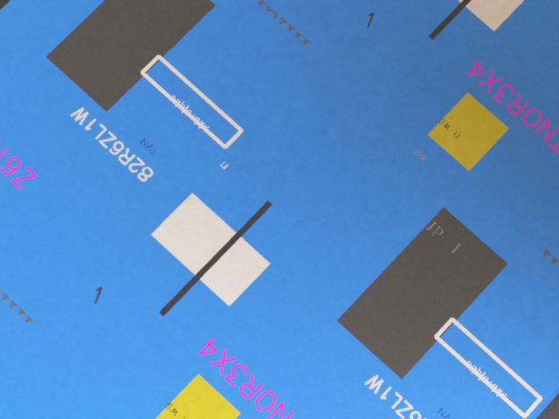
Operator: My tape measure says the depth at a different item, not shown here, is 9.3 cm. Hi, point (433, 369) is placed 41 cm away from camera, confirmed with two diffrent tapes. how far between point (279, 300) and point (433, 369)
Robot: 4 cm
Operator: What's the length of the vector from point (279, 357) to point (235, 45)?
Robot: 8 cm
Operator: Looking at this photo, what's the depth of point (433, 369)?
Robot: 41 cm
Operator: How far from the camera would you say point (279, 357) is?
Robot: 41 cm
